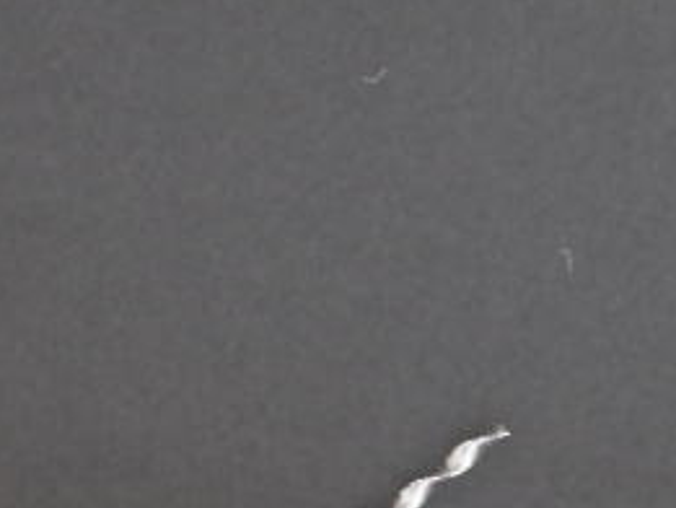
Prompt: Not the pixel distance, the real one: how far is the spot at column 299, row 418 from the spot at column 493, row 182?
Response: about 2.5 inches

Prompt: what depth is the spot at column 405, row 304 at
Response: about 9.6 inches

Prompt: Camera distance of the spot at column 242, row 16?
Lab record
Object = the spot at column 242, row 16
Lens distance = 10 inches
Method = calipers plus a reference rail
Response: 10 inches

